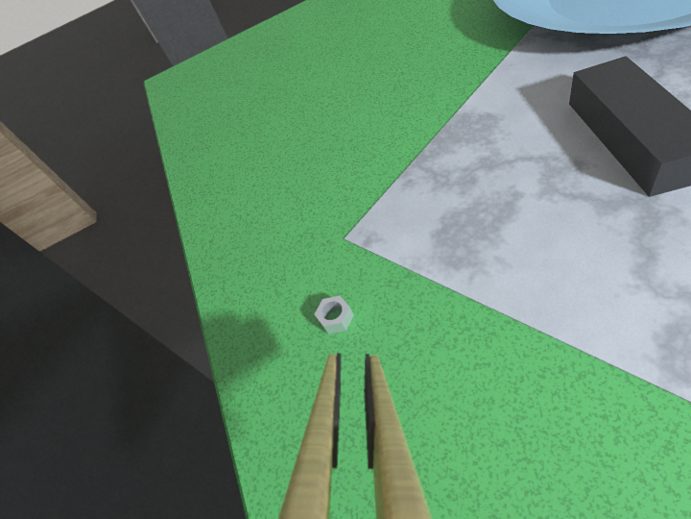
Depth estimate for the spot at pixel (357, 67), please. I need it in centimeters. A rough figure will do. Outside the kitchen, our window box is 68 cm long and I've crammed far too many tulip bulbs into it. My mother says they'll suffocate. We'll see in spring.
37 cm.
